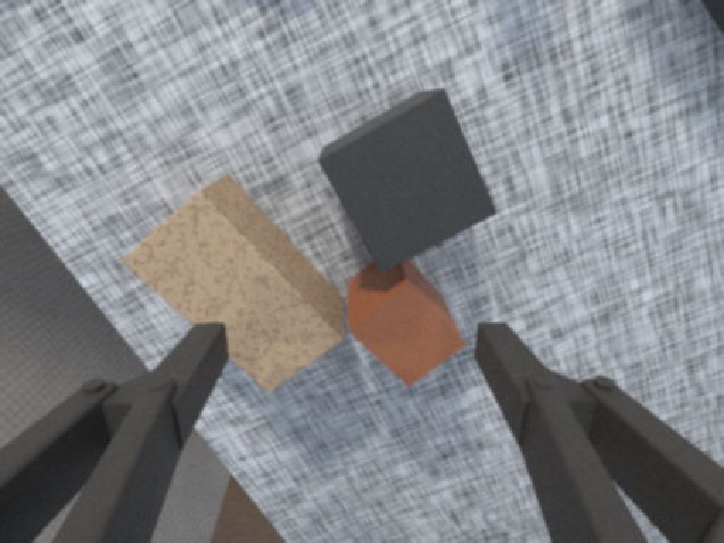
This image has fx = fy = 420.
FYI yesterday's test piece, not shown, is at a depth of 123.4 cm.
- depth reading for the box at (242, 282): 18.9 cm
